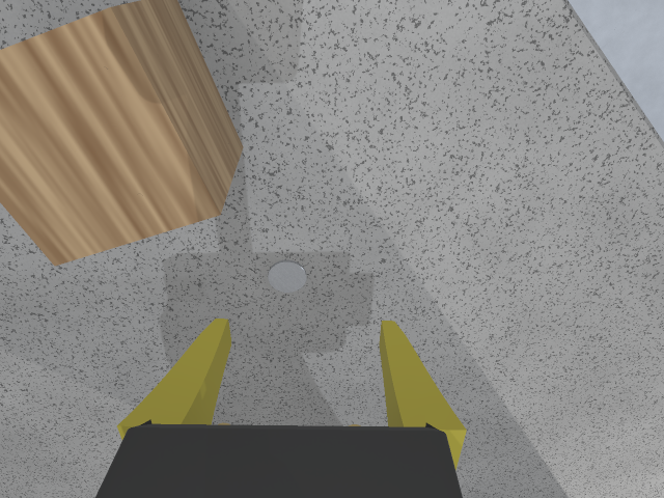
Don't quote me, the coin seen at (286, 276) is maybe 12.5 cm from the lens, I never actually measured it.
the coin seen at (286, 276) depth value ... 20.5 cm.
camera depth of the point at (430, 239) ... 20 cm.
